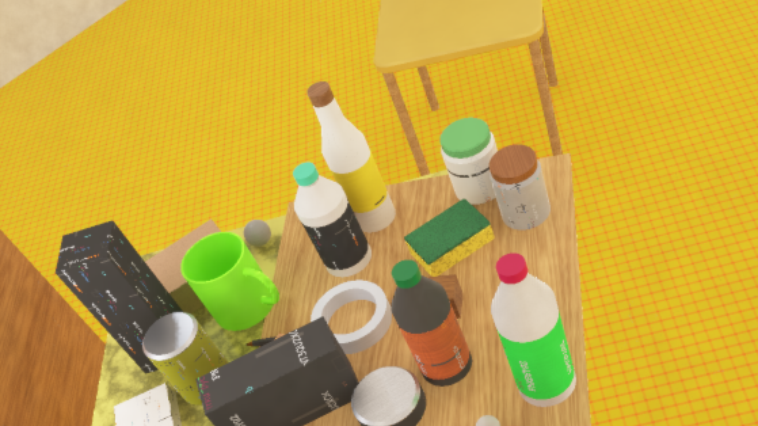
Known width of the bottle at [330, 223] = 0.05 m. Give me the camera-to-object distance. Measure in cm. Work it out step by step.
Real size = 5.0 cm (as stated)
Endpoints: (305, 230), (350, 208)
Size in pixels = sqrt((350 - 305)**2 + (230 - 208)**2) = 50 px
Focal length ~ 900 px
Distance from the camera = focal length * real size / size in pixels = 900 * 5.0 / 50 = 90.0 cm
